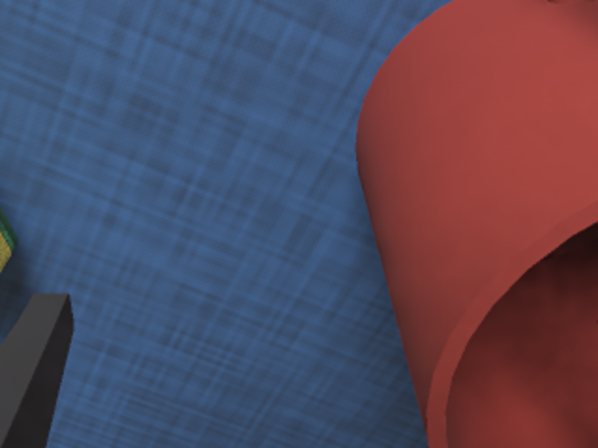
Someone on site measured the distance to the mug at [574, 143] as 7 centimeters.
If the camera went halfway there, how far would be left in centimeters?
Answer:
3.5 cm.
